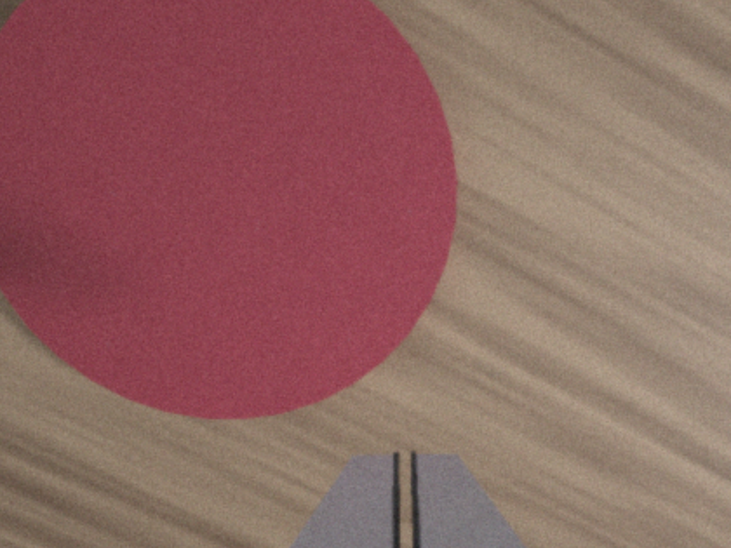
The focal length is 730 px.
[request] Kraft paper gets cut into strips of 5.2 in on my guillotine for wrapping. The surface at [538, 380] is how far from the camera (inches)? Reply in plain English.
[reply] About 6.3 in from the camera.
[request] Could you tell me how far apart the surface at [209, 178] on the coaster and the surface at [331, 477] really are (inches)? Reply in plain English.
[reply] It's about 2.9 in.
